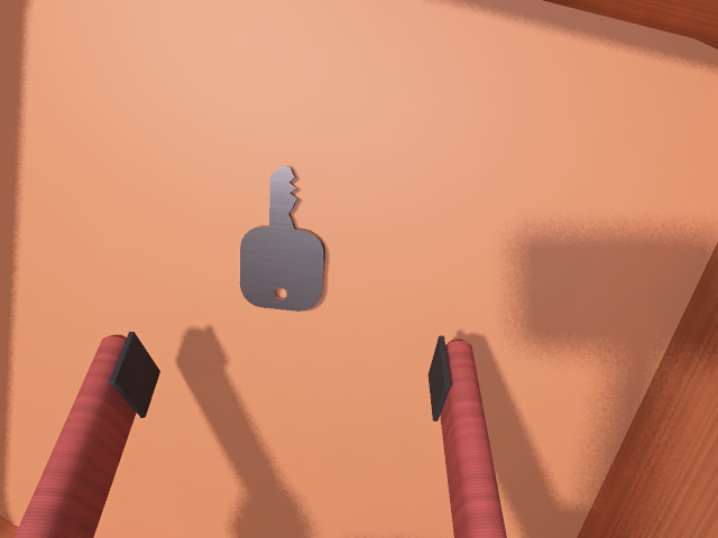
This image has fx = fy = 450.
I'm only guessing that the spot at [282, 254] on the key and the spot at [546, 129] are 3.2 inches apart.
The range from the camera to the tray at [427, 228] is 5.2 inches.
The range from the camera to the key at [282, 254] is 5.3 inches.
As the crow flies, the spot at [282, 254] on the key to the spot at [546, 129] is 3.3 inches.
